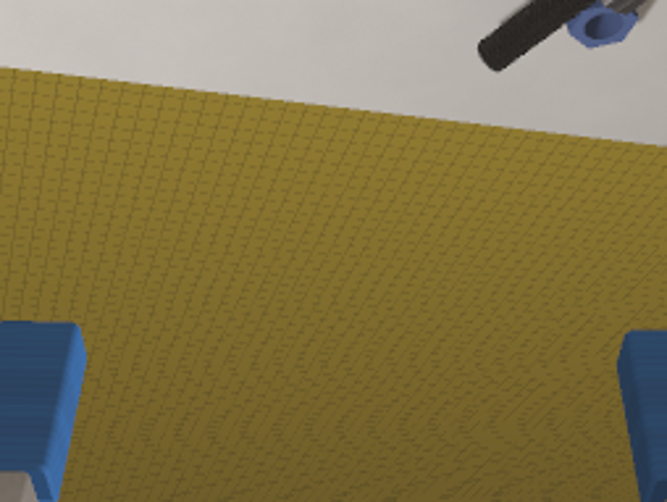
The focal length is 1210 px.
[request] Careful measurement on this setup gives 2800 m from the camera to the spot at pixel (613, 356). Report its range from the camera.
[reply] I think there's been a mix-up: it looks like 2829 millimeters, not 2800 m.
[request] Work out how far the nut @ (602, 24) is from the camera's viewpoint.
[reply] 386 millimeters
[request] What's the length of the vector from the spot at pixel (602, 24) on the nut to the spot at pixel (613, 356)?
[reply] 2528 millimeters
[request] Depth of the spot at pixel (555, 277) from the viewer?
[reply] 2479 millimeters
